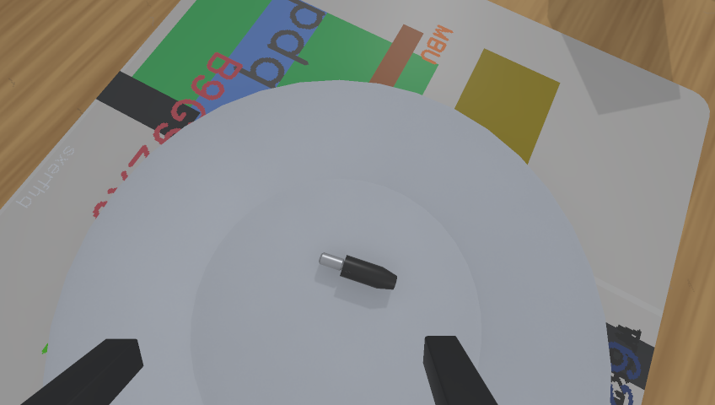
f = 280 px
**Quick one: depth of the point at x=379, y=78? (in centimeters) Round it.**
16 cm.

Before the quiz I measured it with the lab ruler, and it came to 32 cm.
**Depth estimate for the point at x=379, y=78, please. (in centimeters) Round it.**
32 cm.

